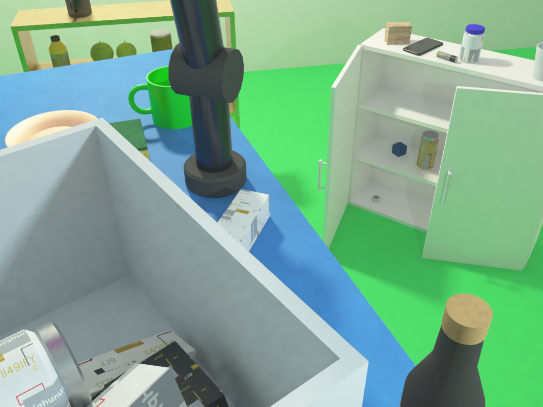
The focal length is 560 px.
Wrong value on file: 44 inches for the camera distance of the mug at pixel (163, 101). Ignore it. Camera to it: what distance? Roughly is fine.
39 inches.

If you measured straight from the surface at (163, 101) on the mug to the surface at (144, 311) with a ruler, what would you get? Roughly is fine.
I get 18 inches.

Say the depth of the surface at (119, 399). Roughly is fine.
Maybe 16 inches.

